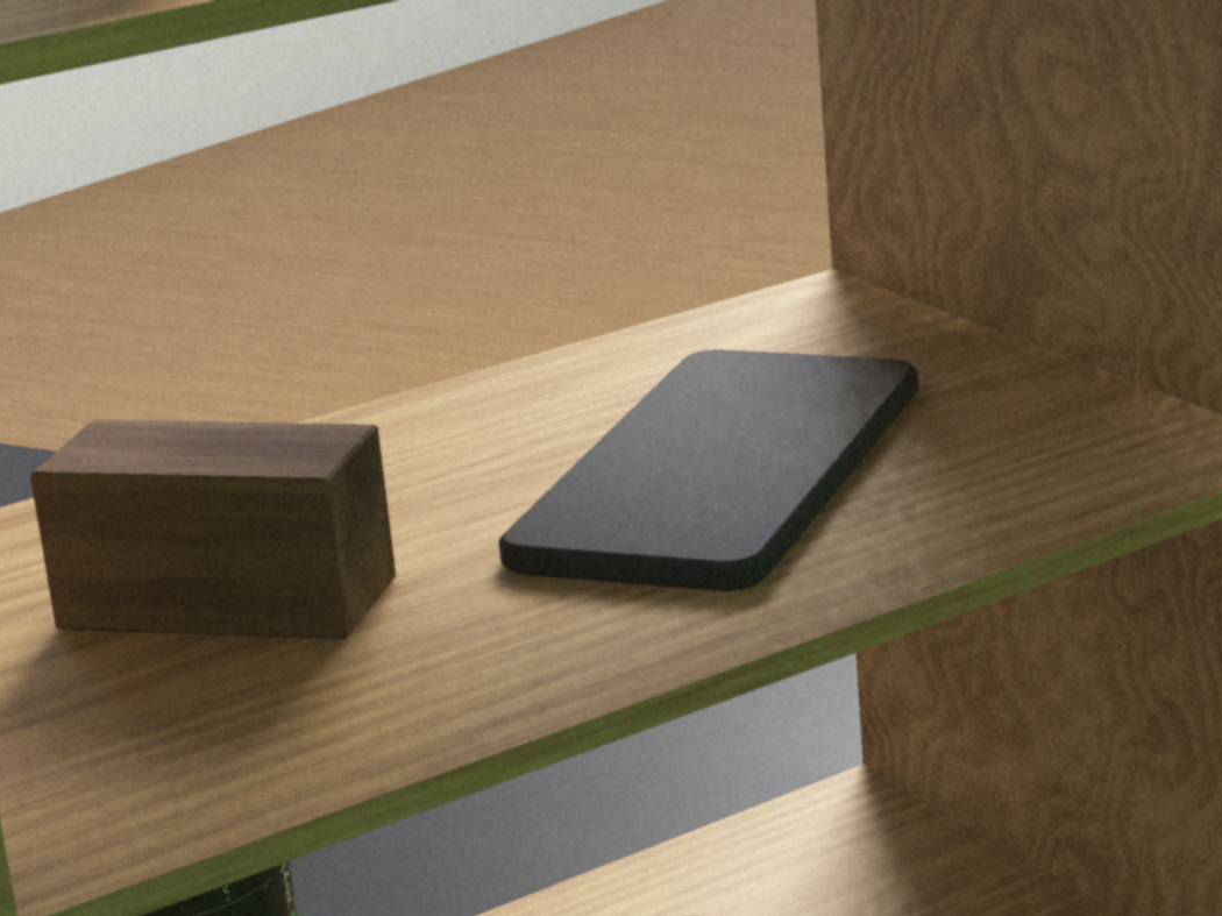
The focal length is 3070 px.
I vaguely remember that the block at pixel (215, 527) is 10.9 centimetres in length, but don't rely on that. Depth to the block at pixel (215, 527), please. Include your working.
True size: about 8.7 cm
Edges: (39, 525), (390, 532)
Size in pixels = sqrt((390 - 39)^2 + (532 - 525)^2) = 351 px
Distance from the camera = focal length * true size / size in pixels = 3070 * 8.7 / 351 = 76.1 cm
